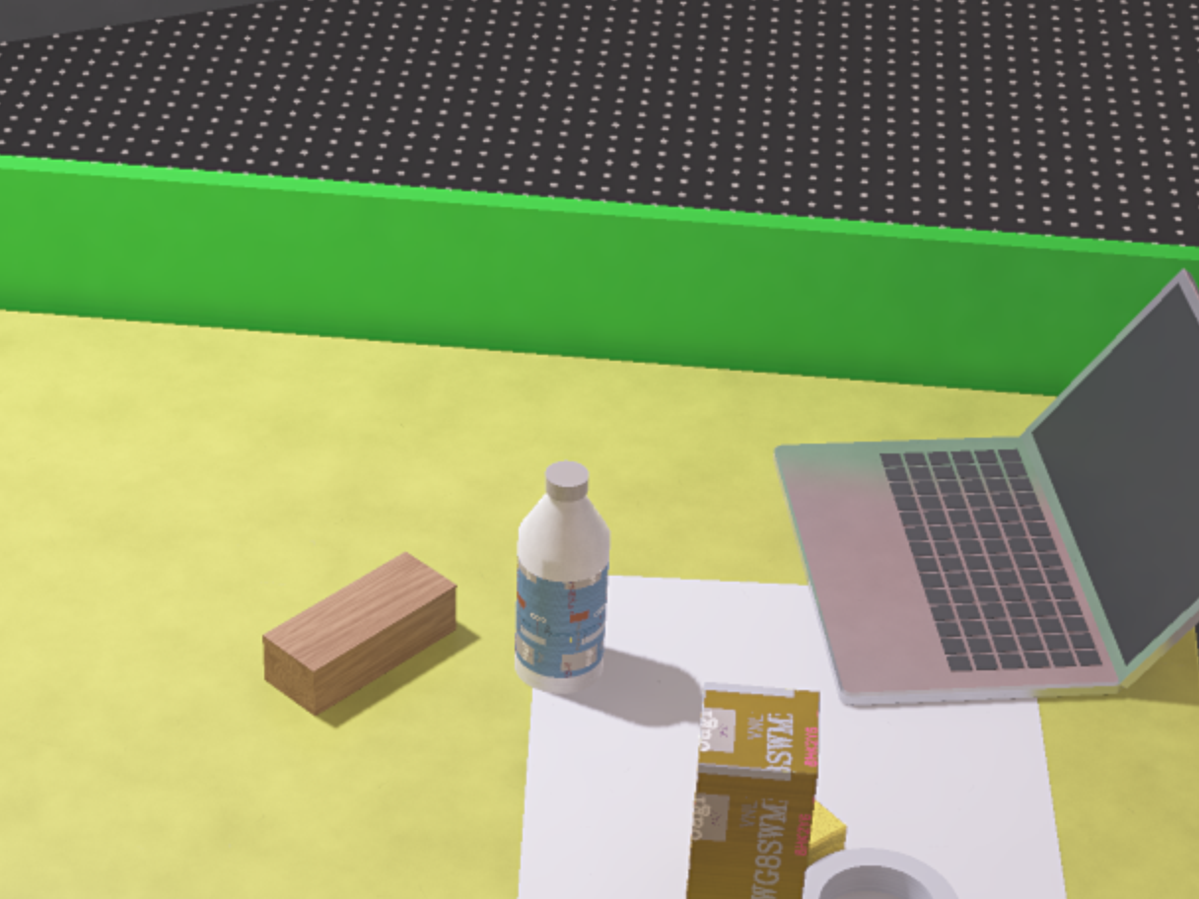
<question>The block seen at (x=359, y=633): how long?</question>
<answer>0.5 feet.</answer>
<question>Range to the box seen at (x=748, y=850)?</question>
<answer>5.3 feet.</answer>
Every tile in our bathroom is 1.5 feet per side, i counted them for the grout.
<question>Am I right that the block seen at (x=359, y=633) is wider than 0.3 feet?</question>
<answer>No.</answer>
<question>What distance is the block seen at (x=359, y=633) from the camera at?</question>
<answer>6.3 feet.</answer>
